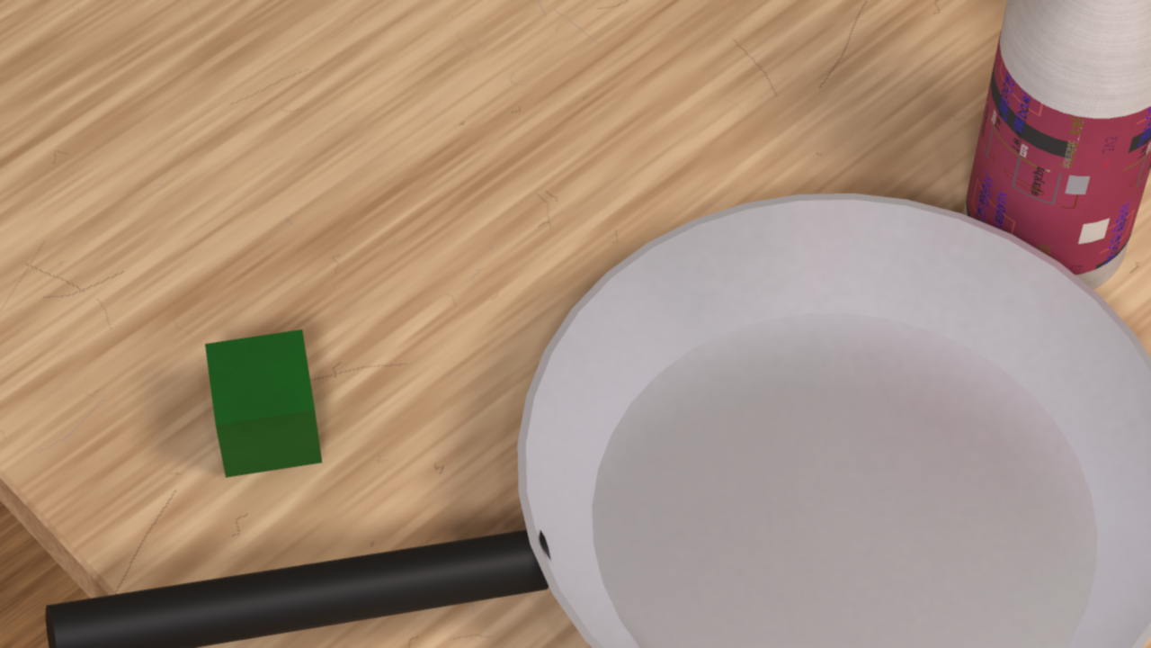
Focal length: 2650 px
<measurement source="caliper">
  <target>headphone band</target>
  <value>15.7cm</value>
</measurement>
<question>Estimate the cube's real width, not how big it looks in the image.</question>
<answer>3.6cm</answer>
